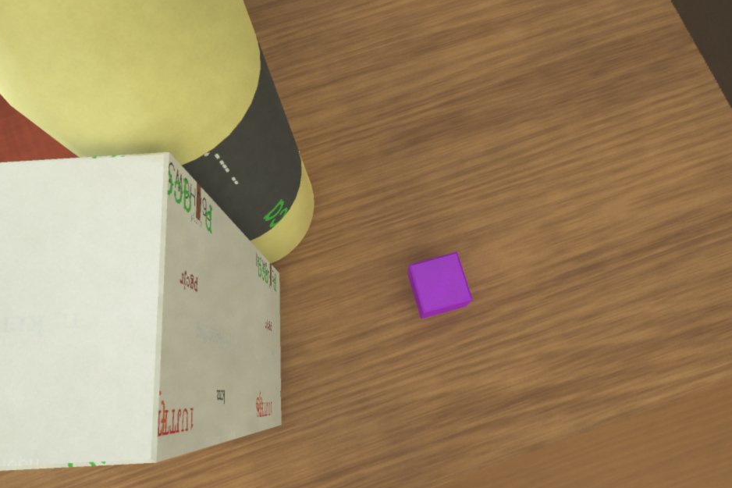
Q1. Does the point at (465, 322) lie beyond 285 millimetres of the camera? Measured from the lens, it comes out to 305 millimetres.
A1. Yes

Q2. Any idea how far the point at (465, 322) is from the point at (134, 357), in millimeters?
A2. 199

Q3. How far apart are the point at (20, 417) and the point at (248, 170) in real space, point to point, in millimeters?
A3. 107

